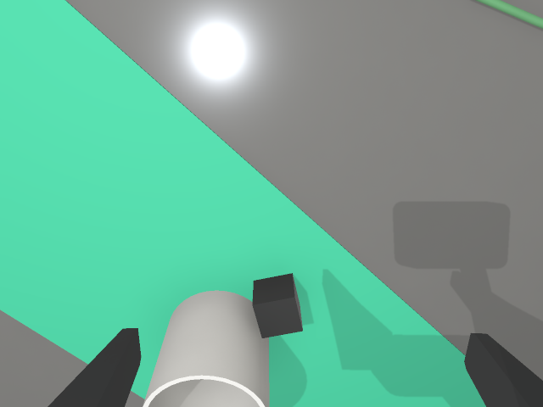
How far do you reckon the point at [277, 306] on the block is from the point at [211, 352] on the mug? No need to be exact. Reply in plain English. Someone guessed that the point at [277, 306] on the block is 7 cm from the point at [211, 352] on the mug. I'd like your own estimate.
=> Looks like 6 cm.
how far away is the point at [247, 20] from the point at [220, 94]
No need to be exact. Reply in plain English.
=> Just about 5 cm.
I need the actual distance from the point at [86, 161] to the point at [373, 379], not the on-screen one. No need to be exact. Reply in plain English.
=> My estimate is 29 cm.
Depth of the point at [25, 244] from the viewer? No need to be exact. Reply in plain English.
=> It's about 32 cm away.
